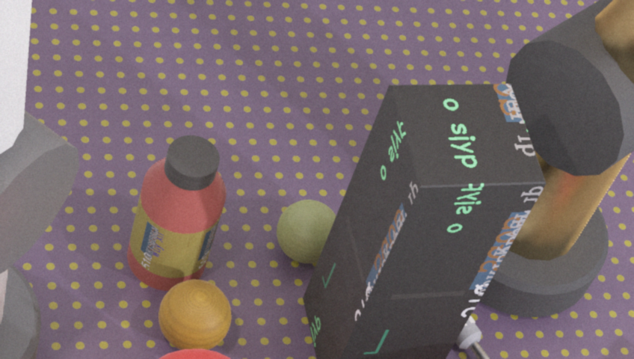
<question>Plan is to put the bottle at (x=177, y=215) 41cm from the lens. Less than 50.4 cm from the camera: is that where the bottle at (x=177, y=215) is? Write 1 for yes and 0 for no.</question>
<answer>0</answer>
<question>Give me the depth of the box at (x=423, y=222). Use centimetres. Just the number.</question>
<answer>77.7</answer>
